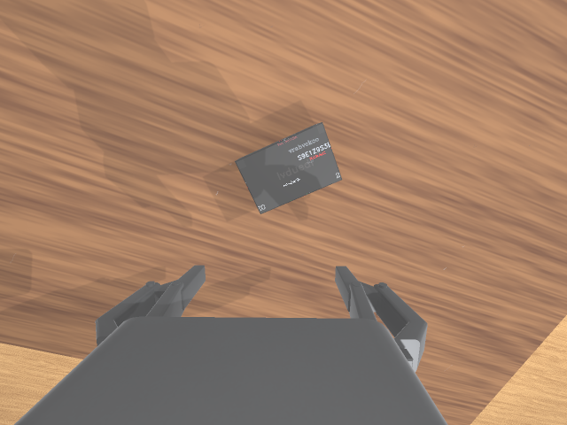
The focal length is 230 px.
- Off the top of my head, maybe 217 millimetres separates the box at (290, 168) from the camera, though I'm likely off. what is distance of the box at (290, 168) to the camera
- ~161 millimetres
